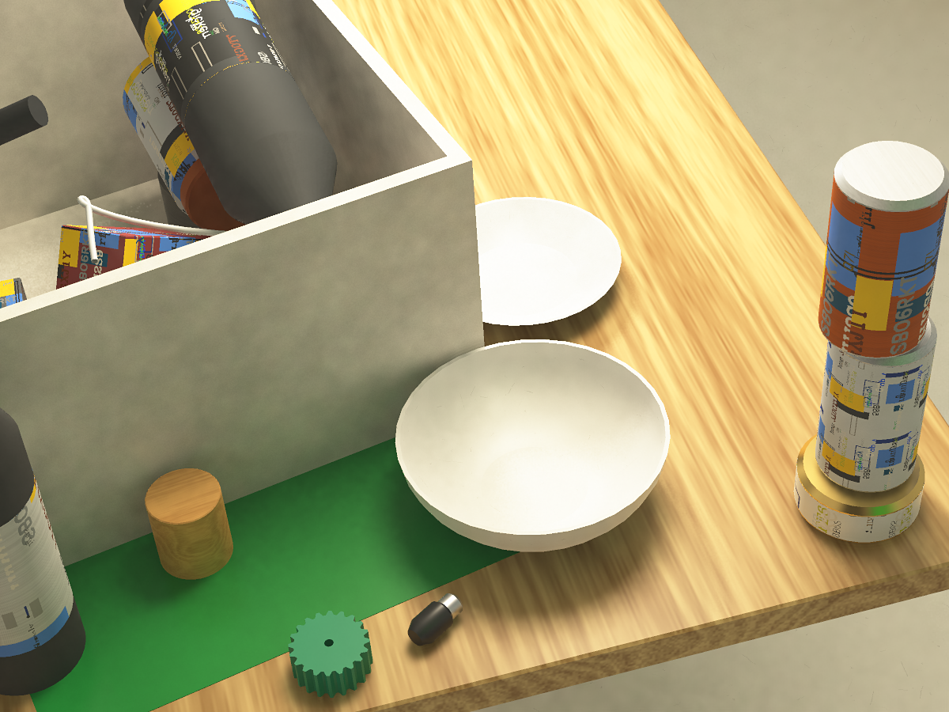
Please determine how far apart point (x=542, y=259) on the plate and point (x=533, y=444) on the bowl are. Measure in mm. 208
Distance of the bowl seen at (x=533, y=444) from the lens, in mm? 1233
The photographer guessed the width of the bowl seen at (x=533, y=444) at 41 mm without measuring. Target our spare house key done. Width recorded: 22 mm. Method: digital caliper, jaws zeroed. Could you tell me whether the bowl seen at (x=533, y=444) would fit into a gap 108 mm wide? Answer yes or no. No.
